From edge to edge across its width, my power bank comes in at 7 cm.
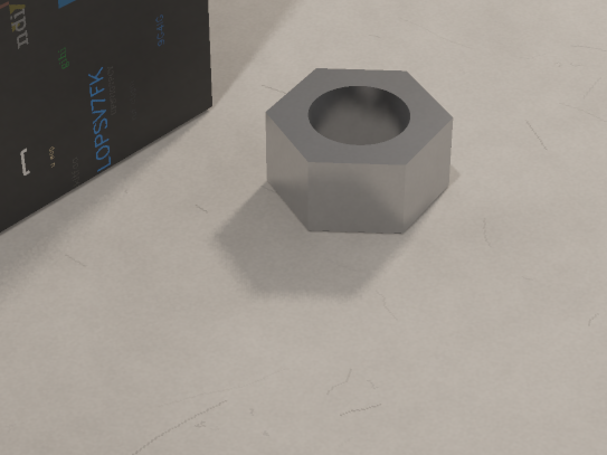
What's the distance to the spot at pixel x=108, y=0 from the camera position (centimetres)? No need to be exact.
approximately 33 cm

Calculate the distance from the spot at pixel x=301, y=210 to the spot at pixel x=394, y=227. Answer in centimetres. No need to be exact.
approximately 2 cm

